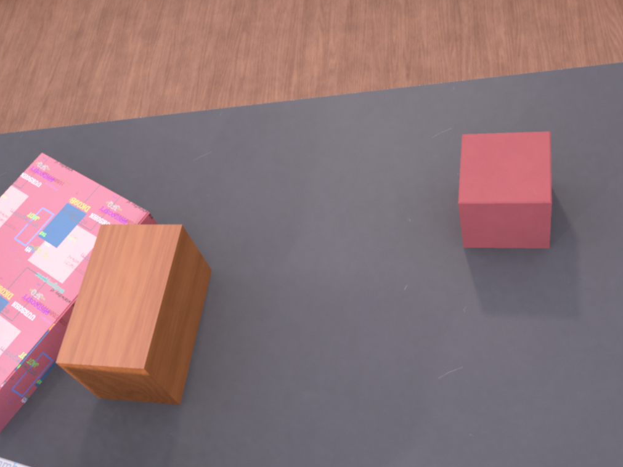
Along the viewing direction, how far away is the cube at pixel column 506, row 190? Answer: About 463mm
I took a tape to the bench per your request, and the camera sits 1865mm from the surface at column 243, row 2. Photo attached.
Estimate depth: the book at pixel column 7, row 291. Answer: About 533mm
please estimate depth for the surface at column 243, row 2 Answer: 1865mm
